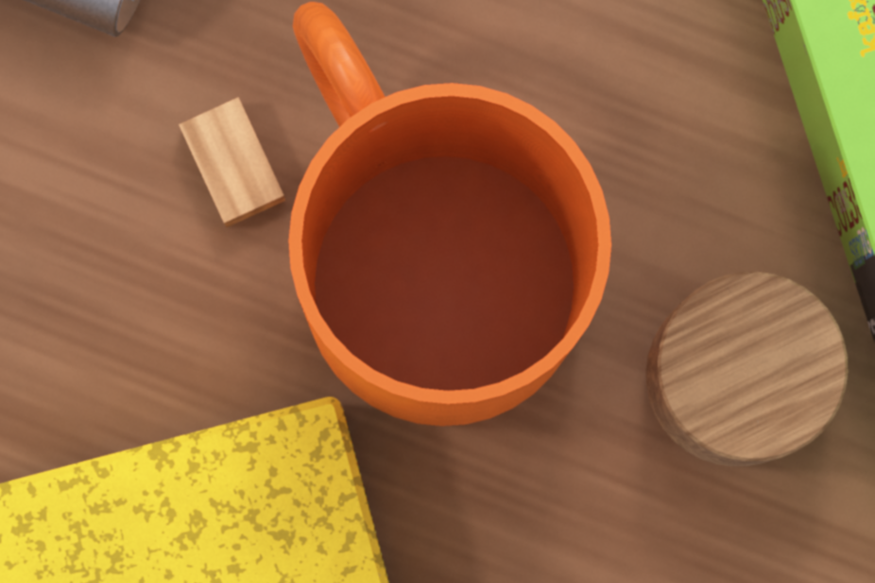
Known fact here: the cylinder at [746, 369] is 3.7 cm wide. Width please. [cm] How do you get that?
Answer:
Physical size: about 3.7 cm (your figure)
No estimate is needed, so the answer is 3.7 cm.
